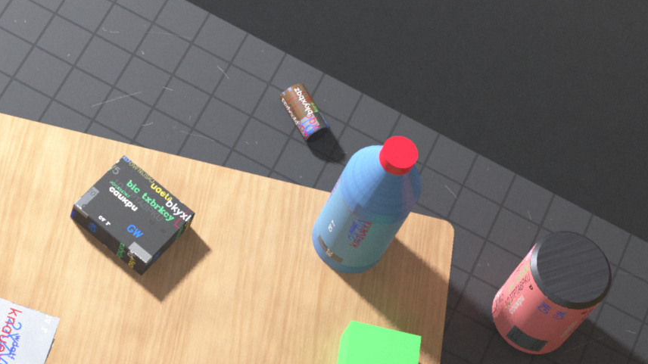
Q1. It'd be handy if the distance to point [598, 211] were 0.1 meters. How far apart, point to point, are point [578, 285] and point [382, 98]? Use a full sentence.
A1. Point [578, 285] and point [382, 98] are 0.6 meters apart.

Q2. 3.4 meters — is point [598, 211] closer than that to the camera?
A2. Yep

